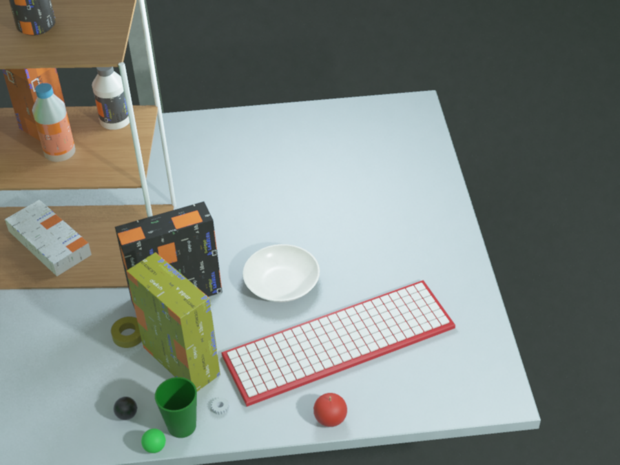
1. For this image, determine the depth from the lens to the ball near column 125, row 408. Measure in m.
1.83 m
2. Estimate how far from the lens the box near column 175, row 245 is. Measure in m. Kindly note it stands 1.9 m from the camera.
1.9 m
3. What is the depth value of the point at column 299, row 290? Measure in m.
2.03 m
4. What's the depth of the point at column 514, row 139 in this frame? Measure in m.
3.34 m
